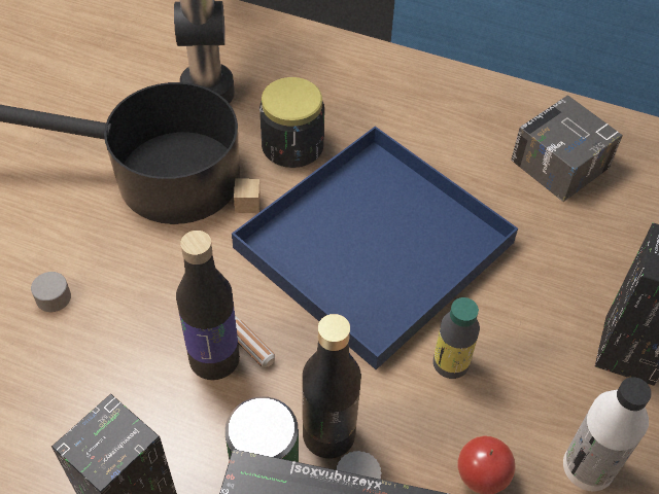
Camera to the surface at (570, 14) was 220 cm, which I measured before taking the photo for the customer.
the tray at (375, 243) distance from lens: 119.9 cm.
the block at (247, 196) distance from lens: 120.4 cm.
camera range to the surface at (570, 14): 220 cm.
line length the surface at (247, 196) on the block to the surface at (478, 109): 38.1 cm.
